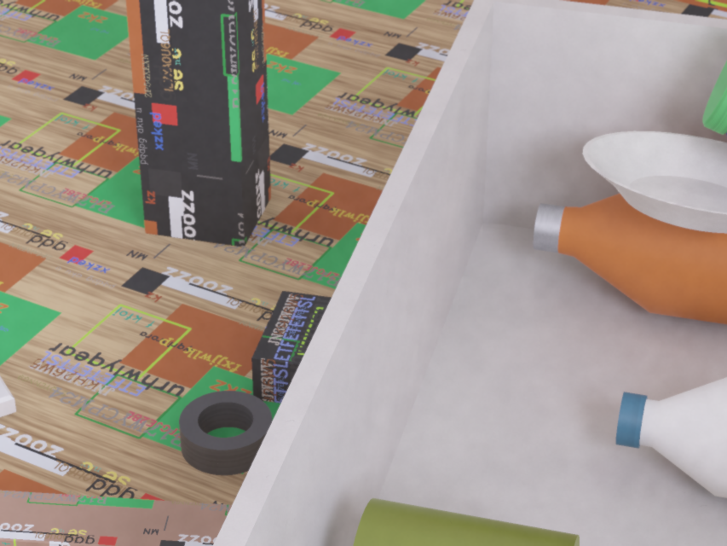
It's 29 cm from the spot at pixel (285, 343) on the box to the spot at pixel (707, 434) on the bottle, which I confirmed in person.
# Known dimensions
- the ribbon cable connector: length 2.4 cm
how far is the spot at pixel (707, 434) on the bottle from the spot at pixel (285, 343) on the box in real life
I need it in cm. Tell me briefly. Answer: Using the given value, 29 cm.
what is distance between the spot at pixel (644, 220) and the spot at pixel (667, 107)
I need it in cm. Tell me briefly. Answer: Straight line: 10.4 cm.
